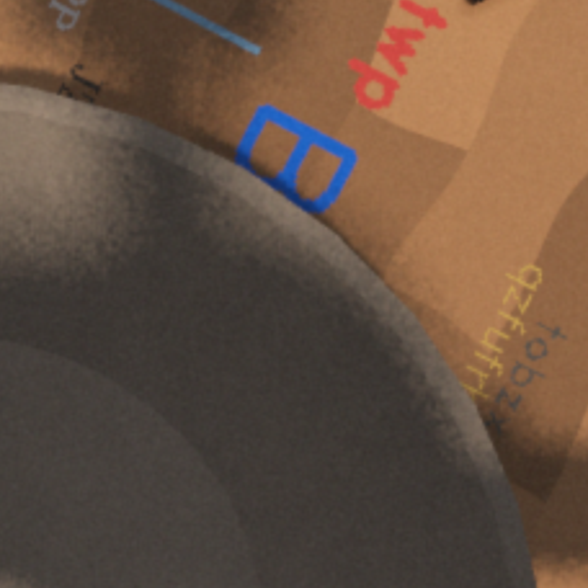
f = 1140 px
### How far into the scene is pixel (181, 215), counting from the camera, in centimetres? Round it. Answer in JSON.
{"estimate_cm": 14}

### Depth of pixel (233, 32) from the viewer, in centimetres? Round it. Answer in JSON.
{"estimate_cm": 15}

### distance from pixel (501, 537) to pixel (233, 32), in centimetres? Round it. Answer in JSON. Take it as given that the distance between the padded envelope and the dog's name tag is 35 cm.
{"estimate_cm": 7}

